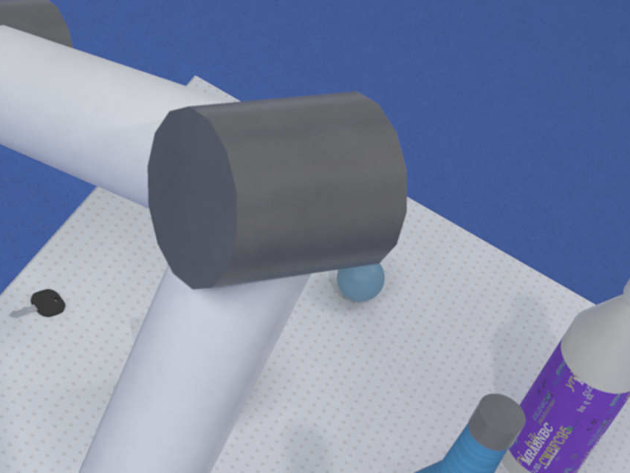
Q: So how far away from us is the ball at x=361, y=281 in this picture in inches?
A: 64 inches
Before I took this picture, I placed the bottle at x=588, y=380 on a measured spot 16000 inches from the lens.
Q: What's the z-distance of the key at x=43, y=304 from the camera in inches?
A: 60.3 inches
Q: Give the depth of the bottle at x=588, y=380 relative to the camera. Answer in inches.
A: Roughly 58.6 inches. The 16000 inches figure must have the wrong number or unit.
